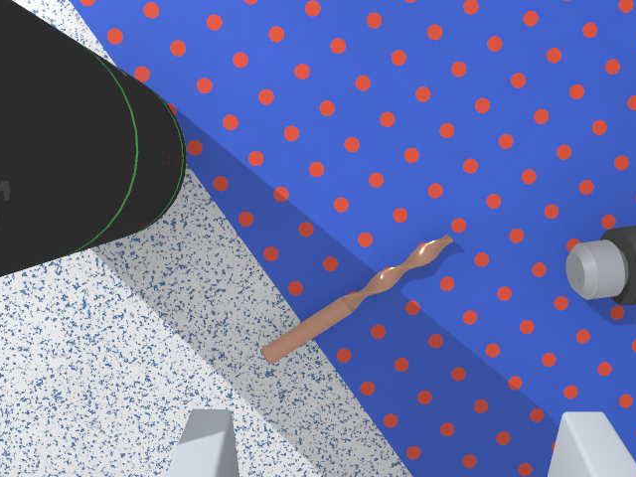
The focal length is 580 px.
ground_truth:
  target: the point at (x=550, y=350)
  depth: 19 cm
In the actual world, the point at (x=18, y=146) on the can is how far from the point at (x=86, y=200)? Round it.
It comes to 3 cm.
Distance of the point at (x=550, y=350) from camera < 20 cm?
Yep.
